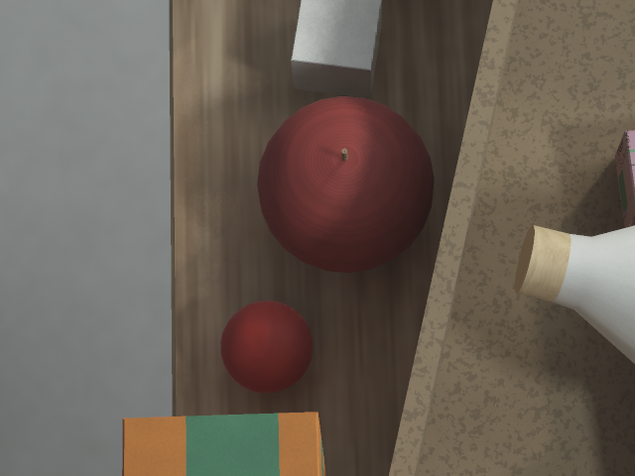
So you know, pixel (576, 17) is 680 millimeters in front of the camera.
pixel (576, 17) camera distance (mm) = 680
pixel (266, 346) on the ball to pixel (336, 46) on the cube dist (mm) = 111
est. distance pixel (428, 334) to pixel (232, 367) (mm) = 91
